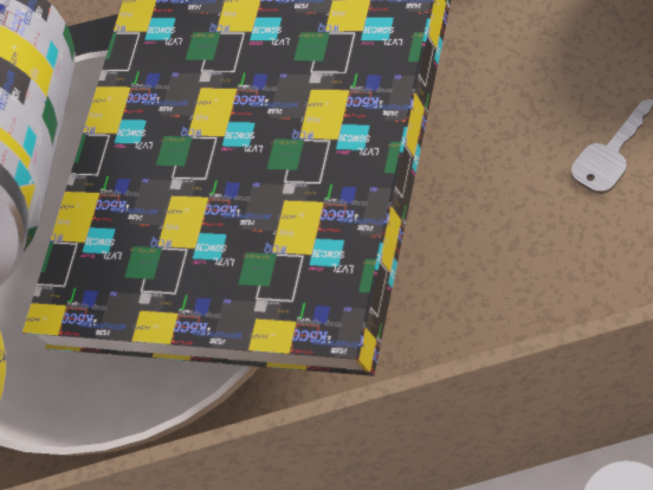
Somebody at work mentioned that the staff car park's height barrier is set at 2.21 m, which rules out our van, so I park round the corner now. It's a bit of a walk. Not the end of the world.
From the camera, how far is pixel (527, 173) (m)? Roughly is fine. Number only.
0.7

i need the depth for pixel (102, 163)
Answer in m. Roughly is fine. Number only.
0.65

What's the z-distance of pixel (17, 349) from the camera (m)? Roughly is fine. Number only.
0.7

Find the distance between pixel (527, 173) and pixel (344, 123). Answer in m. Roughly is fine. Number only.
0.12

